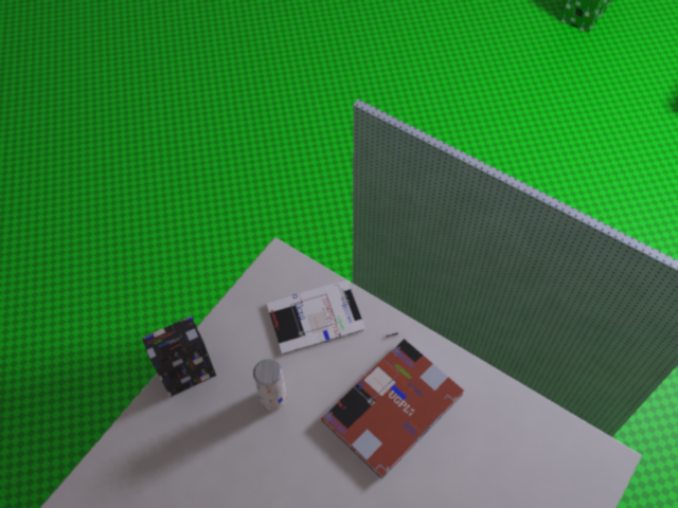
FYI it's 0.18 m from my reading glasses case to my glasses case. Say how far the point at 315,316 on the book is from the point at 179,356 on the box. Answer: 0.31 m
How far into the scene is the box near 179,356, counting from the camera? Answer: 1.41 m
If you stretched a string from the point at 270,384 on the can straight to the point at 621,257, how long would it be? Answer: 0.77 m
